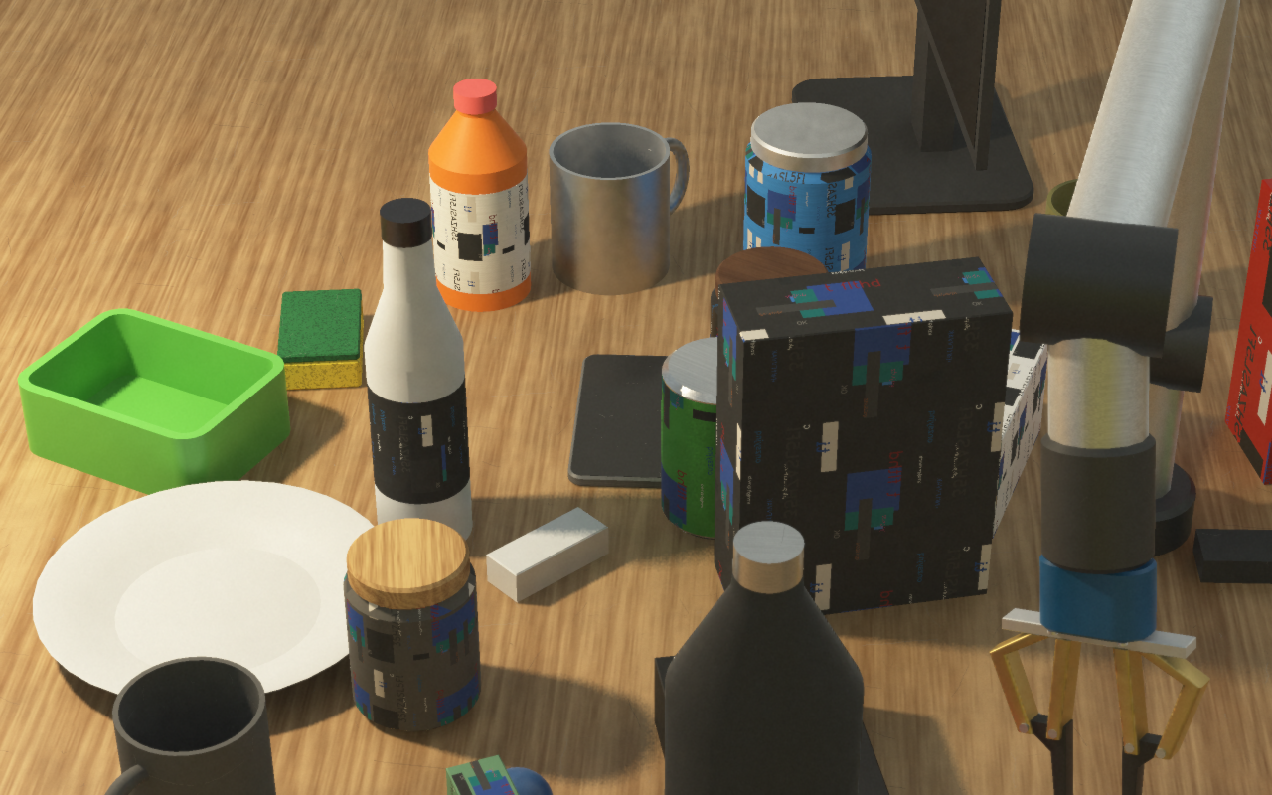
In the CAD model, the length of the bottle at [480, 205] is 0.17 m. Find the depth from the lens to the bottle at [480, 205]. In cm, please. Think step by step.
Real size ≈ 17.0 cm (your figure)
Opposite edges: (473, 78), (485, 312)
Apparent size = √((485 − 473)² + (312 − 78)²) = 234 px
Focal length ≈ 2500 px
Distance = focal length × real size ÷ apparent size = 2500 × 17.0 ÷ 234 = 181.6 cm
